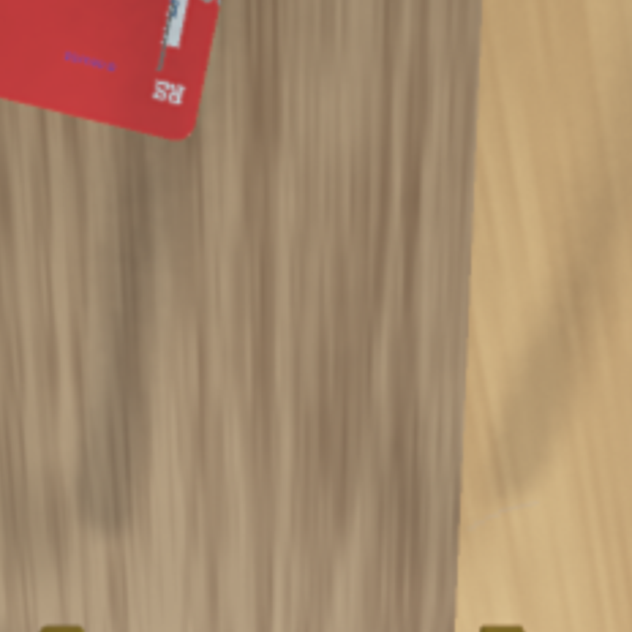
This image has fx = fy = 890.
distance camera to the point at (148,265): 0.15 m.
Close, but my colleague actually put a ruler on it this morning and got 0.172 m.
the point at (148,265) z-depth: 0.172 m.
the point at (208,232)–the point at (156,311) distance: 0.018 m.
